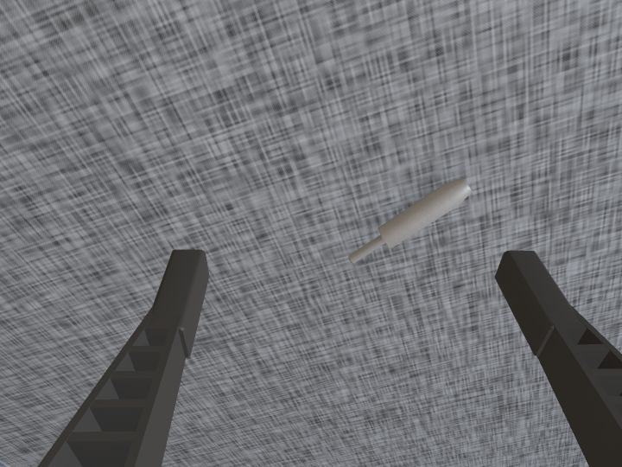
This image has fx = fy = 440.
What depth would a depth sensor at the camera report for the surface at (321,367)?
Roughly 239 mm
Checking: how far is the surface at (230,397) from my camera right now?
Roughly 250 mm
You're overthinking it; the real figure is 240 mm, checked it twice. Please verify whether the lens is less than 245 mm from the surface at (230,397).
Yes
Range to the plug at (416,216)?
Roughly 163 mm
